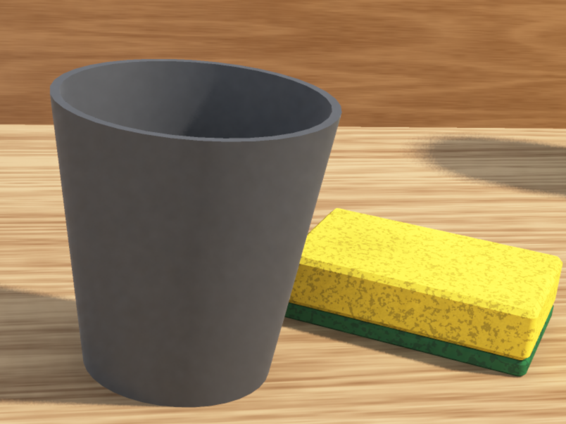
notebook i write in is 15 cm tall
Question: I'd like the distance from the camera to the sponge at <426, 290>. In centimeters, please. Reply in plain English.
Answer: The camera is 43.4 cm from the sponge at <426, 290>.

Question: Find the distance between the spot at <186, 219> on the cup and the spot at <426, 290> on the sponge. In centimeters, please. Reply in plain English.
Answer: Close to 11.5 cm.

